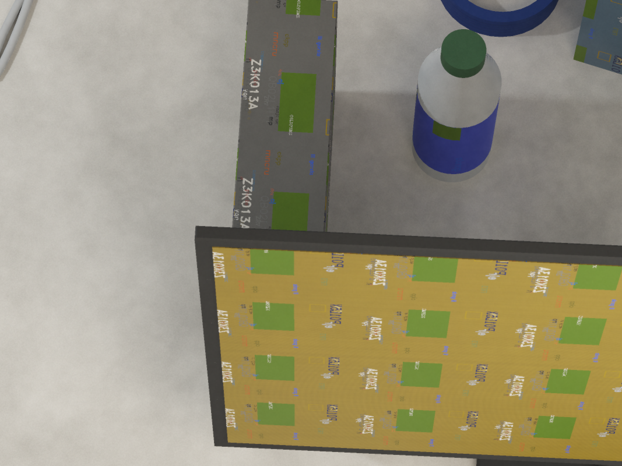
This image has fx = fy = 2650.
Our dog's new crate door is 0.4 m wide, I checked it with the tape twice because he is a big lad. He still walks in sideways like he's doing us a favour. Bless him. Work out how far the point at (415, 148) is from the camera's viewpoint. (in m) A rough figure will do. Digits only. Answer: 1.9
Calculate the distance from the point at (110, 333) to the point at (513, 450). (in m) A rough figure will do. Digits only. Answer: 0.3
